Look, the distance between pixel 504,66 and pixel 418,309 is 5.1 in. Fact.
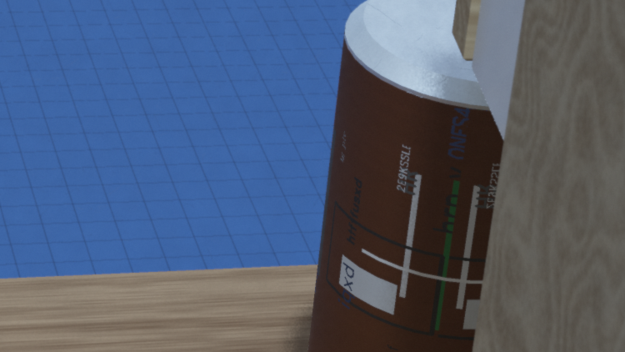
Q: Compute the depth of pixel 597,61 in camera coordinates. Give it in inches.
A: 15.4 in.
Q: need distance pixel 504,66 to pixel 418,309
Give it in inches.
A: 5.1 in.
